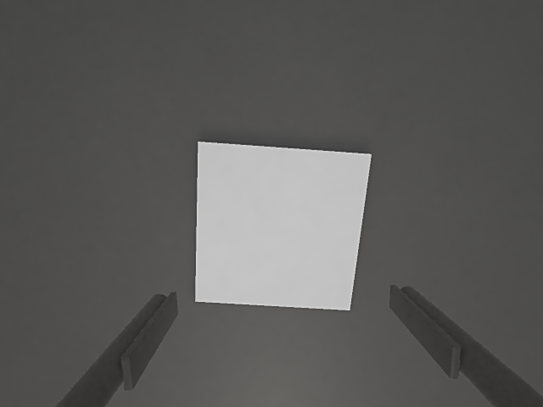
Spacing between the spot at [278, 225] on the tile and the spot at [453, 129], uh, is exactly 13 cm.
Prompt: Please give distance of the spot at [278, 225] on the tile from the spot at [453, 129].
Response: 13 cm

